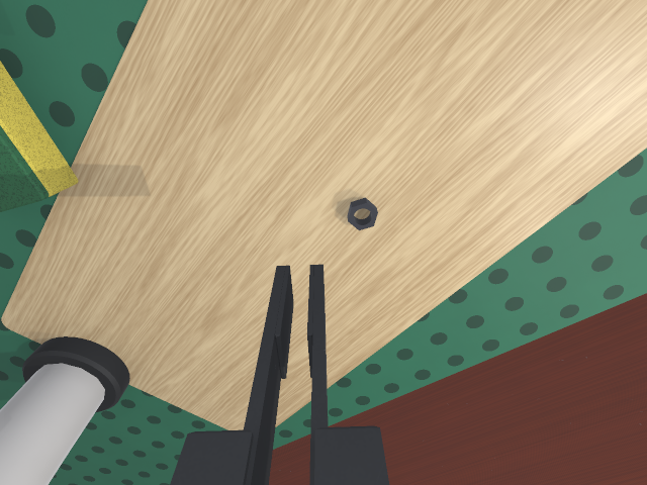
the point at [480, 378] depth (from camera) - 24.5 inches.
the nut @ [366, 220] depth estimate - 9.4 inches.
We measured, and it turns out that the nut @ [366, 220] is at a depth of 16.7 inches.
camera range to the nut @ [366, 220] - 16.7 inches.
